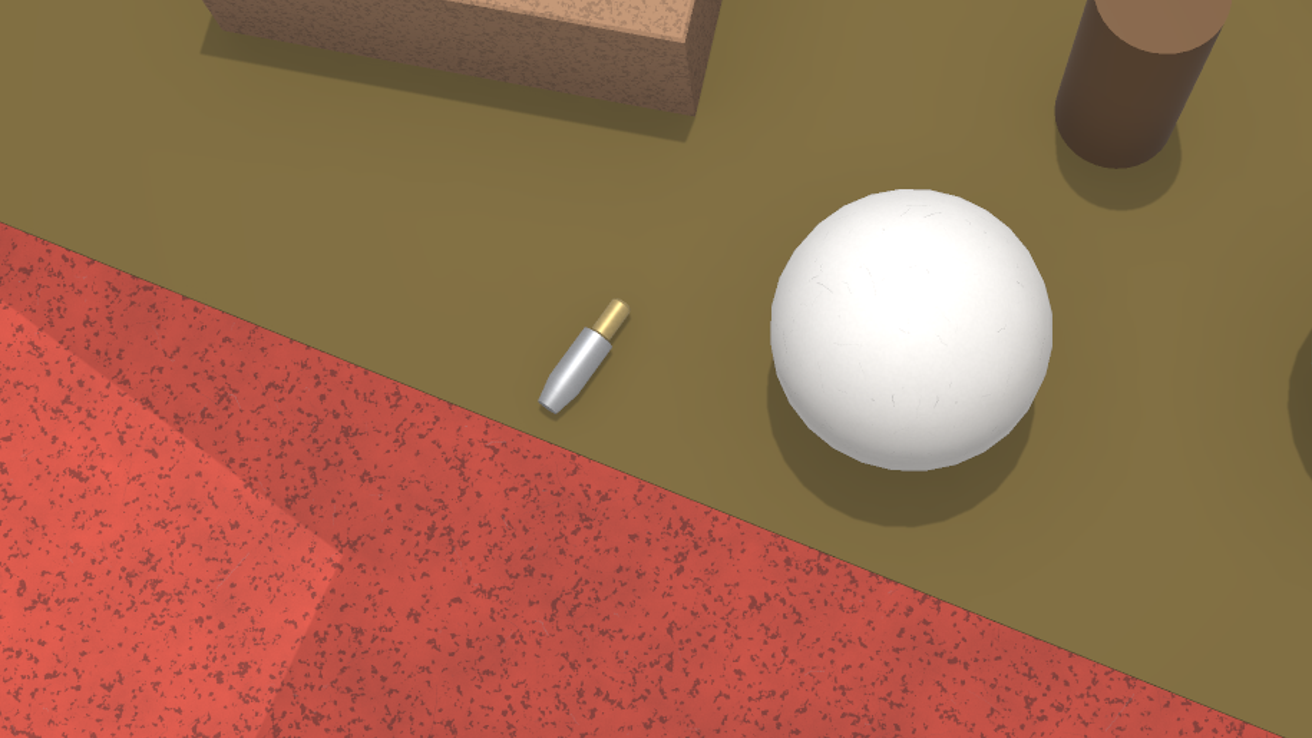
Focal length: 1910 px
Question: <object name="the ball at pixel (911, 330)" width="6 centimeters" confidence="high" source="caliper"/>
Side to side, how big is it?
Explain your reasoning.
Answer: Real span = 6.0 cm (as stated)
There's nothing to calculate: the width is 6.0 cm.
